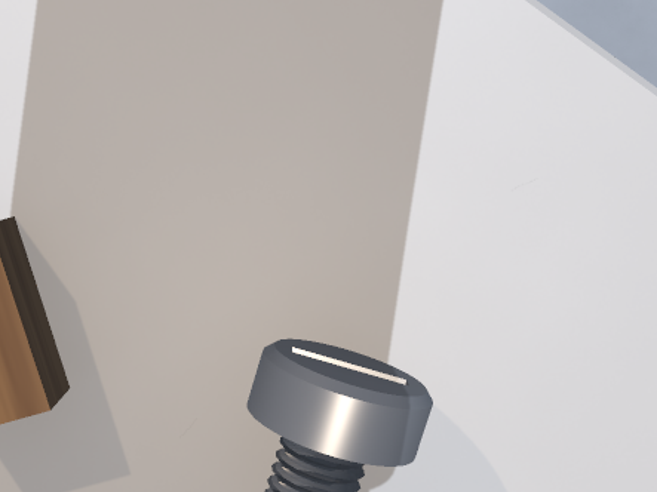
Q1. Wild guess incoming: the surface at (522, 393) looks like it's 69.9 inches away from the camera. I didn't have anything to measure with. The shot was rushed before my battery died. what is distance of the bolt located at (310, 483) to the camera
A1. 7.8 inches

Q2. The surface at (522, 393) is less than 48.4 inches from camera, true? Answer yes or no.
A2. Yes

